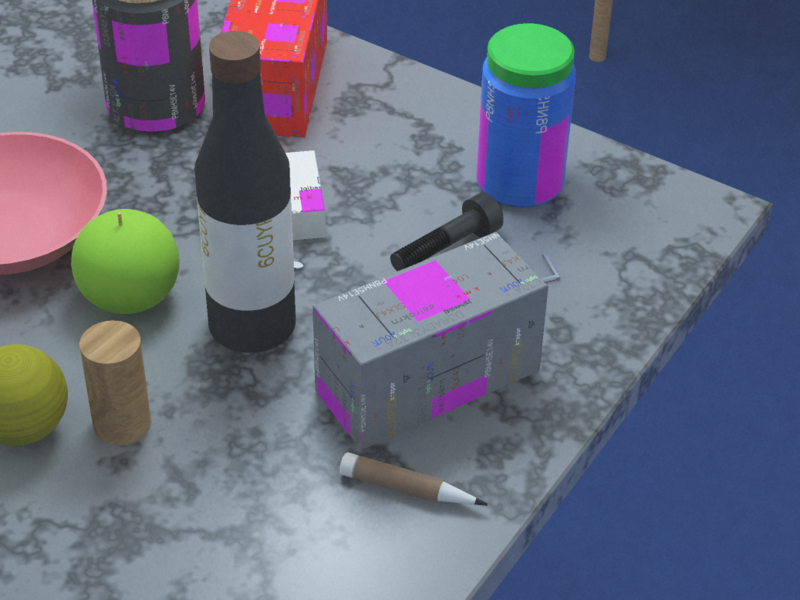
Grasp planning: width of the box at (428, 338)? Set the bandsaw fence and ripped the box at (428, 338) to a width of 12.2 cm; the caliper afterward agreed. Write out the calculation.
Real span = 12.2 cm, as given
So the width is 12.2 cm.
